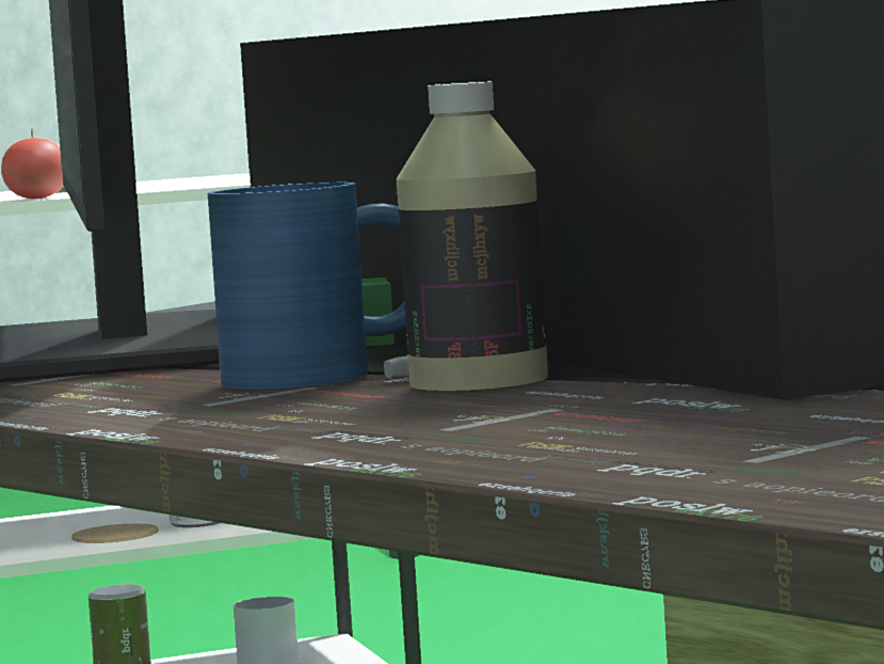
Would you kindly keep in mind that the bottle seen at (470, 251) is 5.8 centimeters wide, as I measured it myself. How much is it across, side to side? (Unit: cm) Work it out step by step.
Actual size = 5.8 cm (as stated)
No estimate is needed, so the answer is 5.8 cm.
